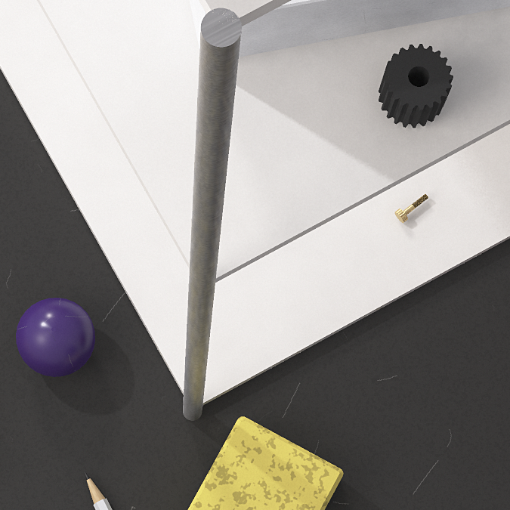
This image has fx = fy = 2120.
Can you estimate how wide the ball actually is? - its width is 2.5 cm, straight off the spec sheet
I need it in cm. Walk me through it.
True size ≈ 2.5 cm, as given
There's nothing to calculate: the width is 2.5 cm.
